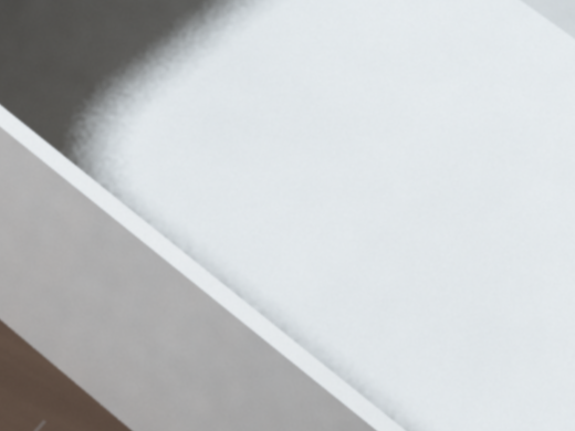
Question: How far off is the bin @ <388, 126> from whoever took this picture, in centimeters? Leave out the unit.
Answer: 64.5

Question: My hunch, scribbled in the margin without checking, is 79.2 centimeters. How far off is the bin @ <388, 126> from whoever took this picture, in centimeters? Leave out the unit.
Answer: 64.5

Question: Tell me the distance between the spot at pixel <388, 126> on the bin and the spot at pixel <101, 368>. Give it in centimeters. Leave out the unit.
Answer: 9

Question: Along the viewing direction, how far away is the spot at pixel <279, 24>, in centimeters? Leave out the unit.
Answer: 66.1

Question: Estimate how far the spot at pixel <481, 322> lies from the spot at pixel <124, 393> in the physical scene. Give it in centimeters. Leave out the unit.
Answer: 7.5

